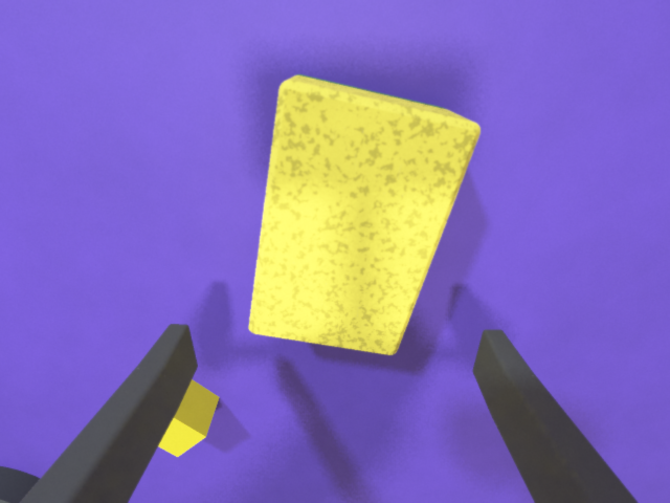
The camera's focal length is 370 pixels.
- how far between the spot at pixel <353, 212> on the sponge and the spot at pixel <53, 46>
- 4.5 inches.
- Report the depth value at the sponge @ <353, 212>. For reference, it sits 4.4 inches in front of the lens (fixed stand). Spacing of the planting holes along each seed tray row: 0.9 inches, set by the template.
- 4.4 inches.
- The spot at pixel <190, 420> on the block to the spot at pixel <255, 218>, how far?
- 4.2 inches.
